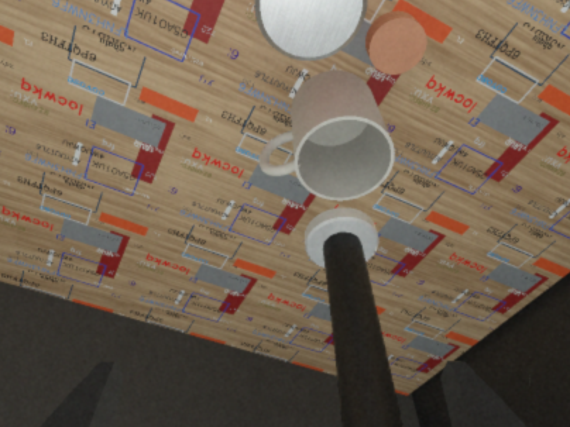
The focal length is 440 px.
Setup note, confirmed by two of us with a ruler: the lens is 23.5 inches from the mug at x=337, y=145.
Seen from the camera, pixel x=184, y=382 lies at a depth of 31.3 inches.
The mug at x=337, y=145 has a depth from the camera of 23.5 inches.
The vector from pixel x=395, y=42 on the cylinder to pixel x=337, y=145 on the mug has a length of 6 inches.
